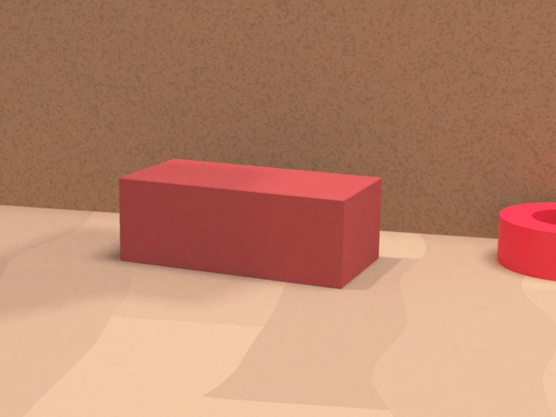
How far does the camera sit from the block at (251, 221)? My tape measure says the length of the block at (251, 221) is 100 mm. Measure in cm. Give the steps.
True size ≈ 10.0 cm (given)
Edges: (119, 211), (379, 234)
Size in pixels = √((379 − 119)² + (234 − 211)²) = 261 px
Focal length ≈ 1150 px
Depth = focal length × true size ÷ size in pixels = 1150 × 10.0 ÷ 261 = 44.1 cm
